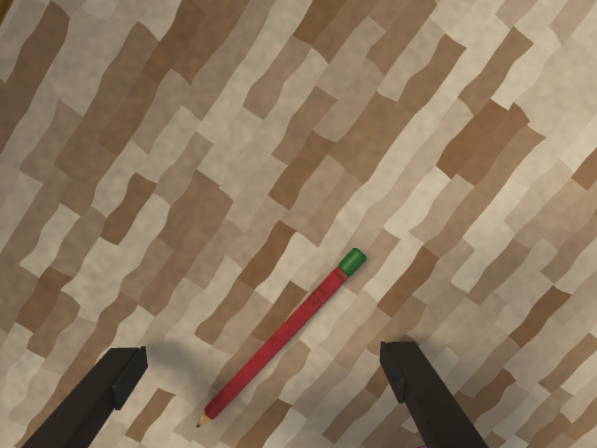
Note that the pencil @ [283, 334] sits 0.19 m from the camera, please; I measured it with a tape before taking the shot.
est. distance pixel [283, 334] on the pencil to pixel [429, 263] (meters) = 0.09
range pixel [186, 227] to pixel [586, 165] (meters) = 0.22
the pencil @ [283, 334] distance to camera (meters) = 0.19
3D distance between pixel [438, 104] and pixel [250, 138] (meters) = 0.1
